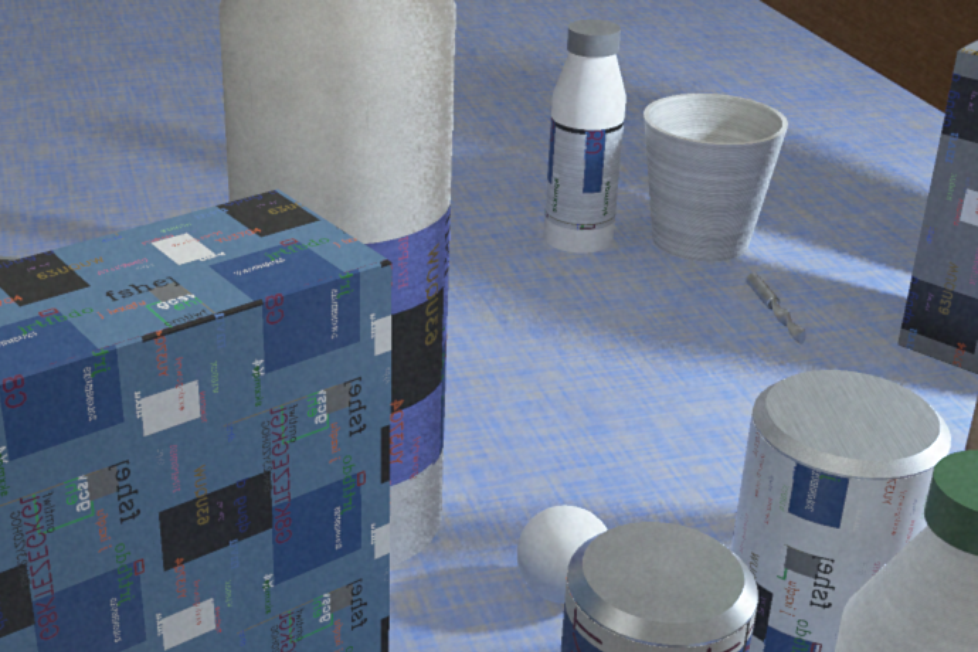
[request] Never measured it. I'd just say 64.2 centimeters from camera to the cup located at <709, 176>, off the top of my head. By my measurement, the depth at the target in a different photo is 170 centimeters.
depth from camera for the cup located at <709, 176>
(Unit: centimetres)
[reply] 83.7 centimeters
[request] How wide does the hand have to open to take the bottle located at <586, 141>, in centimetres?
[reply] 4.1 centimeters
